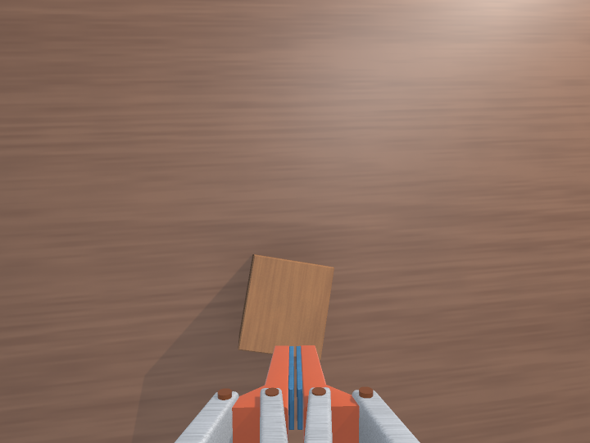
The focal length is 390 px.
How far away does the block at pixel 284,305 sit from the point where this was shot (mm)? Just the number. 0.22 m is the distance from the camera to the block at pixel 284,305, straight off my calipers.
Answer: 220
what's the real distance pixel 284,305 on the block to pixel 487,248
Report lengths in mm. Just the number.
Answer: 163
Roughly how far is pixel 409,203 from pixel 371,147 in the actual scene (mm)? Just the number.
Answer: 49
